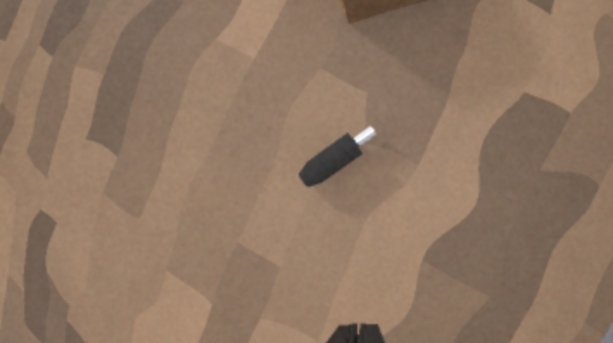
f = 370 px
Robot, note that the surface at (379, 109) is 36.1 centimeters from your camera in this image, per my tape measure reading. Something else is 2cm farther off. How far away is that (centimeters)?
That would be 38.1cm.
